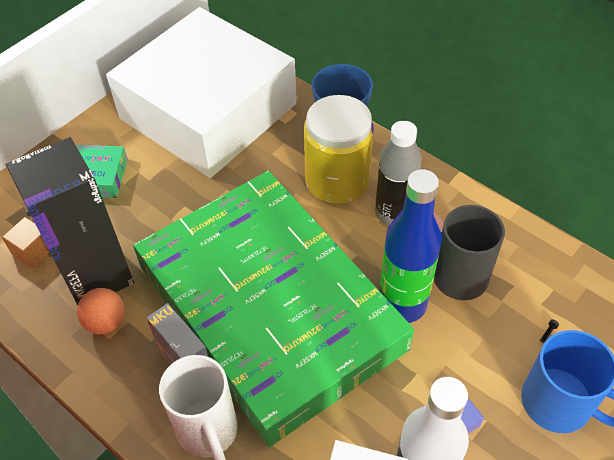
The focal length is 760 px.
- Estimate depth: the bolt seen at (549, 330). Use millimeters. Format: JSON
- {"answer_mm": 894}
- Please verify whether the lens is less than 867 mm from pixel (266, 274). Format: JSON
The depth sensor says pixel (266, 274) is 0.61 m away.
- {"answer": true}
